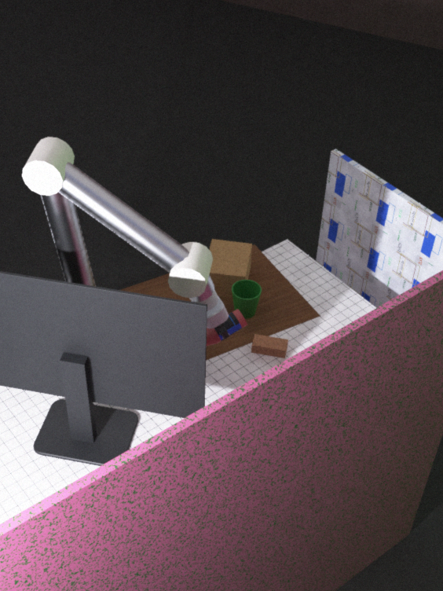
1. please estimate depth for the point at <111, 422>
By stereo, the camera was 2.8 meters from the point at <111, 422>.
2.8 meters
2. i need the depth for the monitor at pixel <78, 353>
2.51 meters
